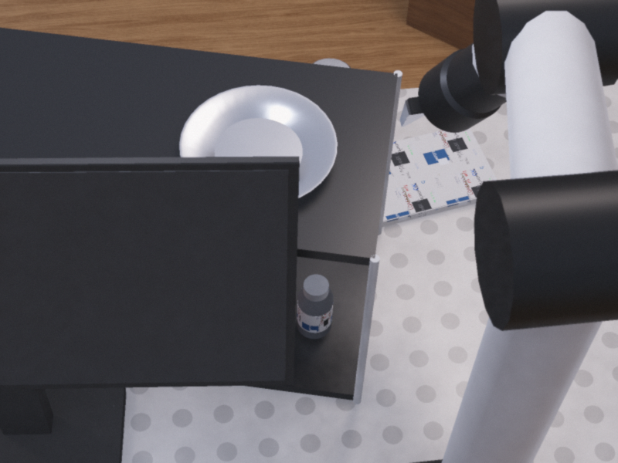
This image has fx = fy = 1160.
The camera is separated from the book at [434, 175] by 1573 millimetres.
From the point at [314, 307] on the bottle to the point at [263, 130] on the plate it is 247 millimetres.
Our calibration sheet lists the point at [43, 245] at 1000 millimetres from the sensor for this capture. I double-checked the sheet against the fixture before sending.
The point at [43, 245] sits 1000 millimetres from the camera.
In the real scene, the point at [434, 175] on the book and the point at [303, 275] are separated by 241 millimetres, point to point.
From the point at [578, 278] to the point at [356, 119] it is 529 millimetres.
